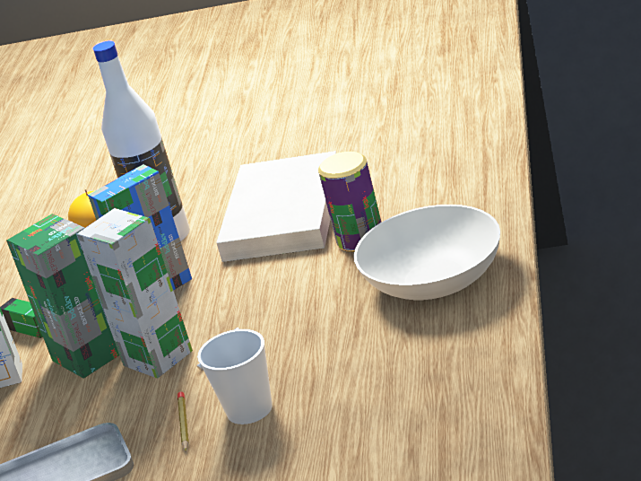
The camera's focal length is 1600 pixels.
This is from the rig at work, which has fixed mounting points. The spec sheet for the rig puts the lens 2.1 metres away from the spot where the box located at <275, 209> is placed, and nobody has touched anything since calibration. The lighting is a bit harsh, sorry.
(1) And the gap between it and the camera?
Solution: 2.1 metres
